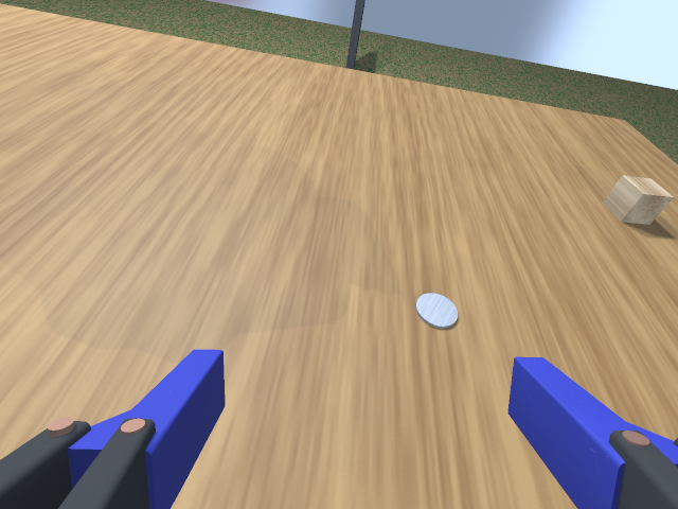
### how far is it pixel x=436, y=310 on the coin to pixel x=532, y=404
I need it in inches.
4 inches

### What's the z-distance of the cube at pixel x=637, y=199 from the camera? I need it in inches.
12 inches

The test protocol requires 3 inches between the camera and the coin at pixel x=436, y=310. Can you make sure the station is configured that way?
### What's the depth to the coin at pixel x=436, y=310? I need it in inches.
8 inches

